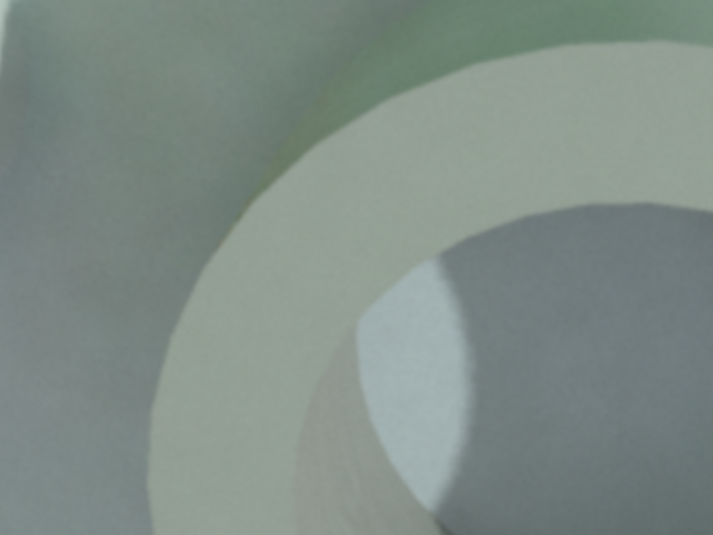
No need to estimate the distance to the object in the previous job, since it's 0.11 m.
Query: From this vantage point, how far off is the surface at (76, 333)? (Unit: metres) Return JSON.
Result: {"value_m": 0.271}
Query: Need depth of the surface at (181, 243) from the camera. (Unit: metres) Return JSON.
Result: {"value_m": 0.264}
